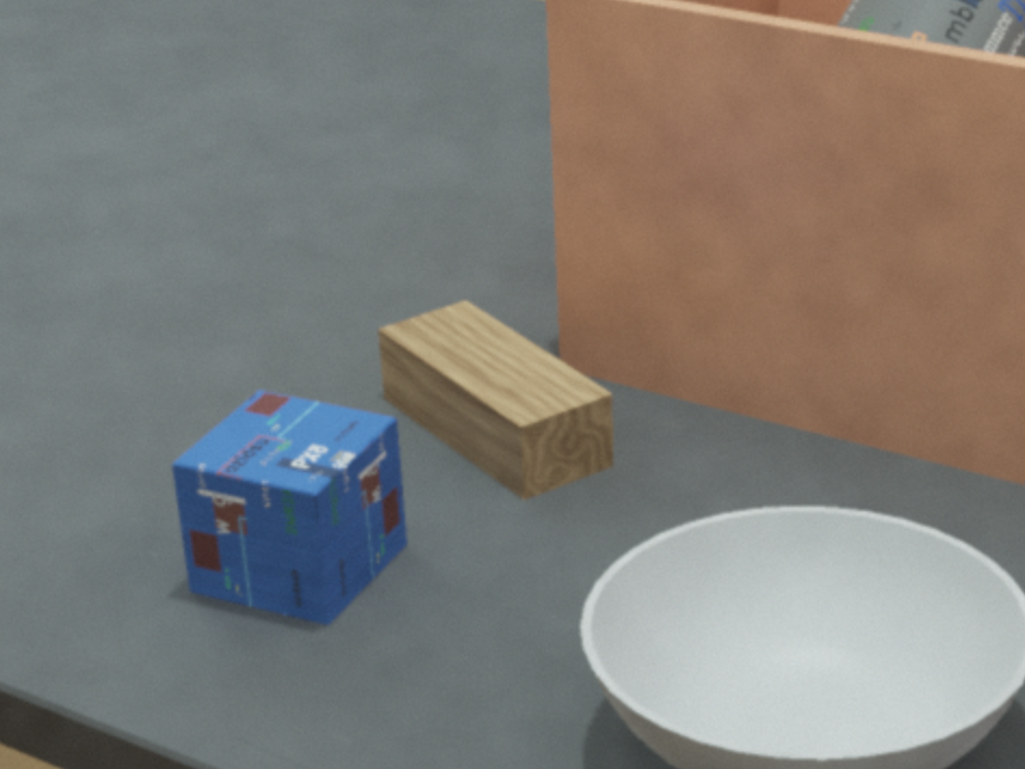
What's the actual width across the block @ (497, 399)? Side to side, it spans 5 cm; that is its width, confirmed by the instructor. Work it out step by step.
Actual span = 5.0 cm, as given
There's nothing to calculate: the width is 5.0 cm.
